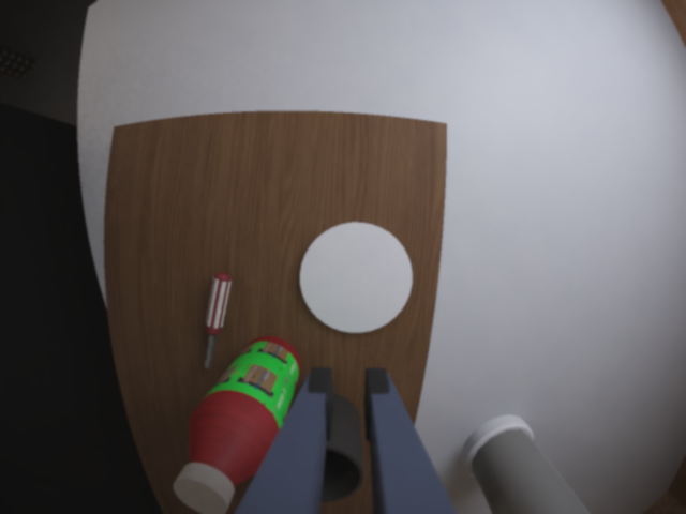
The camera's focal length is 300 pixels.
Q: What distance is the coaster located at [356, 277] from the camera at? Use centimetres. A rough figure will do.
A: 26
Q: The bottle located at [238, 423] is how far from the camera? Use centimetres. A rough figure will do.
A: 15
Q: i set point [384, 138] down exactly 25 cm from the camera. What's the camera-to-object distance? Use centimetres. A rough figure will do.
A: 25
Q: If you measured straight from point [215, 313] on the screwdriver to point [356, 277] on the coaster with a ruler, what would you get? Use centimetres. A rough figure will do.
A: 13
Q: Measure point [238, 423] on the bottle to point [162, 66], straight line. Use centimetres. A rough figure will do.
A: 34
